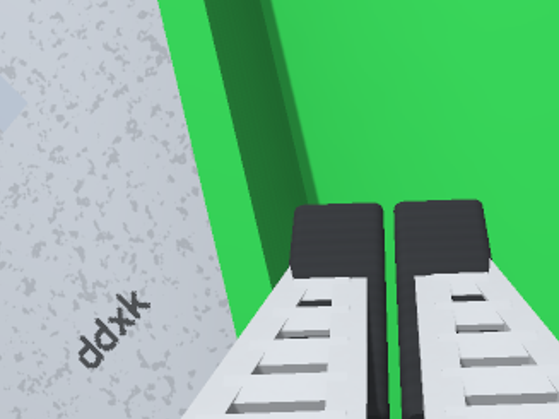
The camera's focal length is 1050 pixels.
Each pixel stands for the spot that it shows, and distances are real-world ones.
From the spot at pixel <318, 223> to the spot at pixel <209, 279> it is 0.11 m.
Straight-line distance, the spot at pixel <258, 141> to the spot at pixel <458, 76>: 0.04 m.
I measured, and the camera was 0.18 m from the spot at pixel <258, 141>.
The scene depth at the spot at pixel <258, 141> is 0.18 m.
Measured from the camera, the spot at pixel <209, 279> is 0.21 m away.
